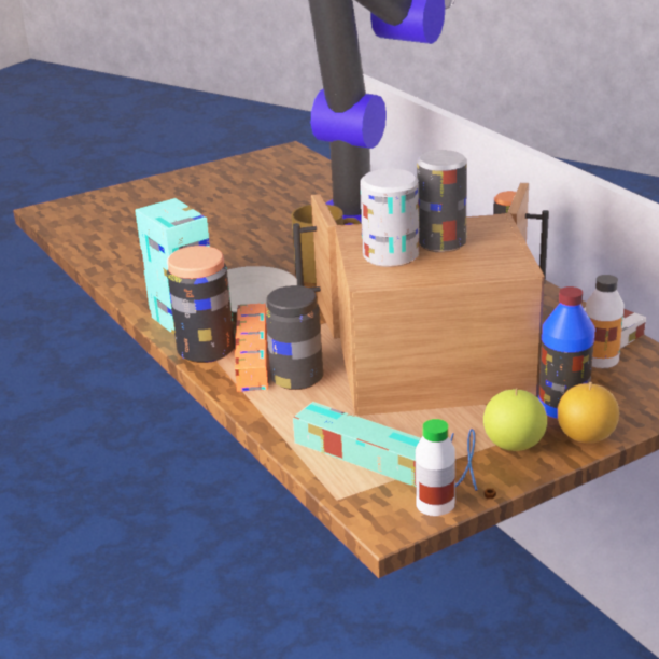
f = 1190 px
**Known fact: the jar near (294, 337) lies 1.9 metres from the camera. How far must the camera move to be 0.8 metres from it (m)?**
1.1 metres

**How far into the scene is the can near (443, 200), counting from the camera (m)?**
1.84 metres

